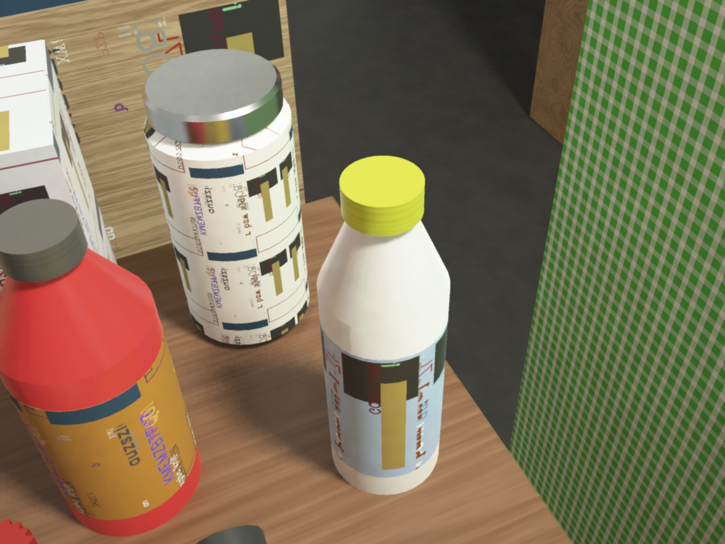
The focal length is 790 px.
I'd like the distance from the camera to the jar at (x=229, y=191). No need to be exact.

36 cm

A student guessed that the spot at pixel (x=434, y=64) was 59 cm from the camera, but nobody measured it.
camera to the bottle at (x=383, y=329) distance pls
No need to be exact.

29 cm

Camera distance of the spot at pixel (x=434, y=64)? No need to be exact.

208 cm

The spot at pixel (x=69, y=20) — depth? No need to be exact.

49 cm

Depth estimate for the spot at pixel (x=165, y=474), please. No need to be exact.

34 cm

